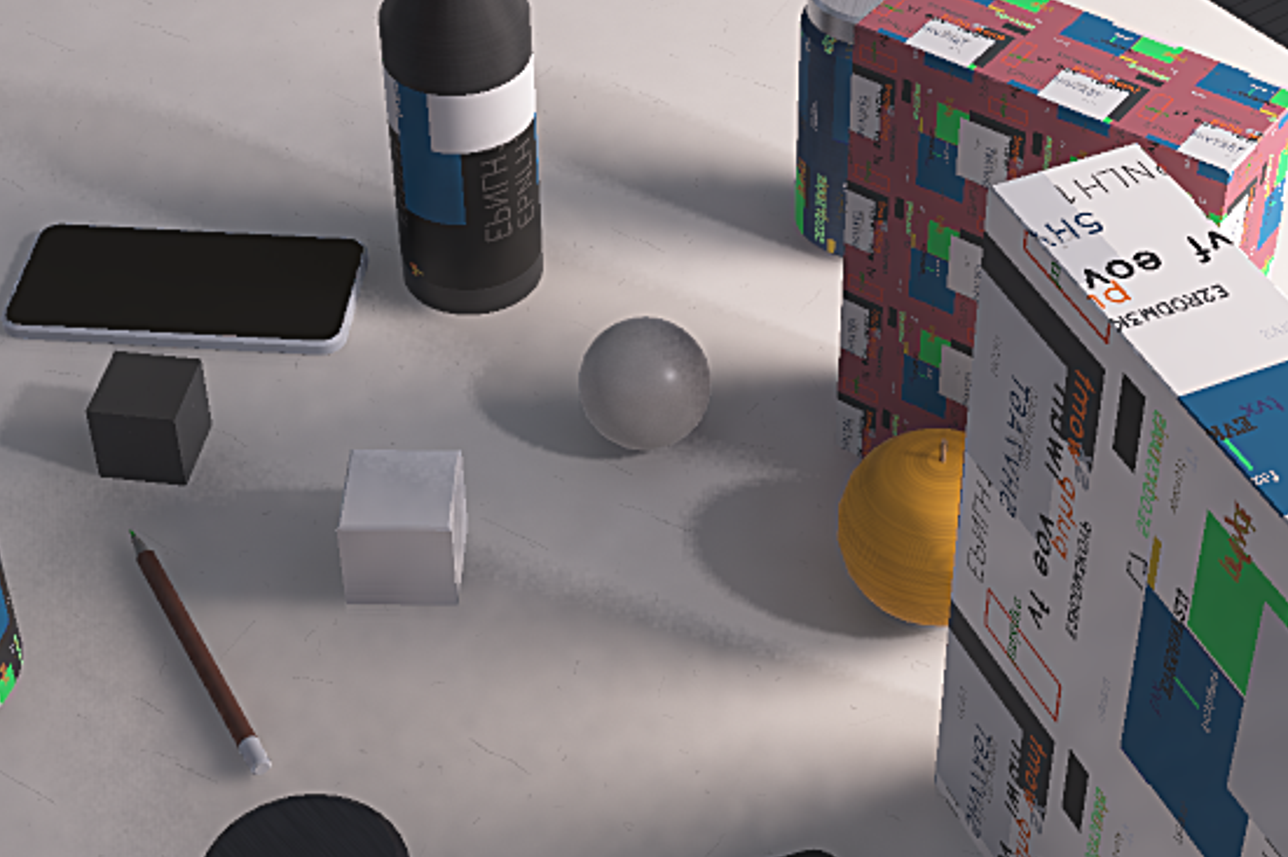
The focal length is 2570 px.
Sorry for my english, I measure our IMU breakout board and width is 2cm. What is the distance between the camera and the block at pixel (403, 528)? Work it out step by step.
True size ≈ 5.0 cm
Edge pixels: (338, 528), (467, 528)
Size in pixels = 467 - 338 = 129 px
Distance = focal length · true size / size in pixels = 2570 · 5.0 / 129 = 99.6 cm
